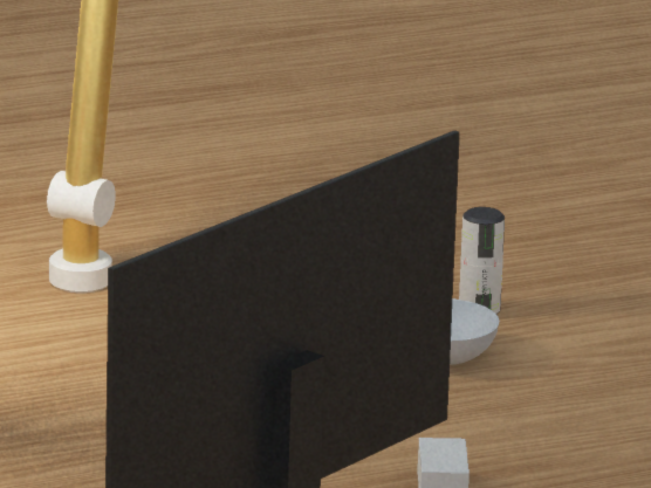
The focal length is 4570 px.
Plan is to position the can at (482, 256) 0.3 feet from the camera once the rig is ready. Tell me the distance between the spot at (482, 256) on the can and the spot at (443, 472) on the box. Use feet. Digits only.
1.9
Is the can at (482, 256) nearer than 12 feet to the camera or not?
No.
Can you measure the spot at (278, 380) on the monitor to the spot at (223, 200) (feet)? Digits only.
4.1
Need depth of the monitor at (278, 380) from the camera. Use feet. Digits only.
16.1
